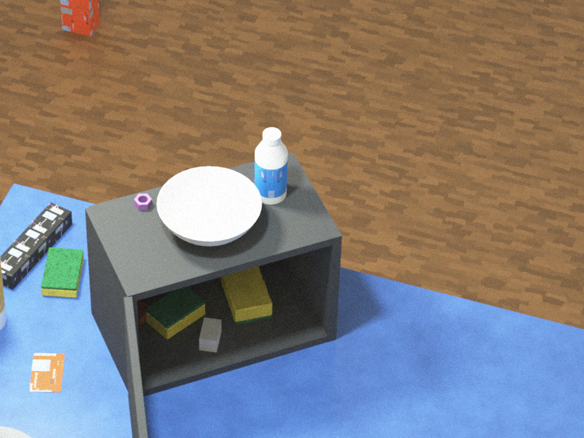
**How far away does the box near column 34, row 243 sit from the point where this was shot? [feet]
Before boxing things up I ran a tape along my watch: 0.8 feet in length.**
12.9

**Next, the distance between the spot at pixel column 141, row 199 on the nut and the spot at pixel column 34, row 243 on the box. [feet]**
1.1

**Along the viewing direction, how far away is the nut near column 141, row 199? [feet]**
12.2

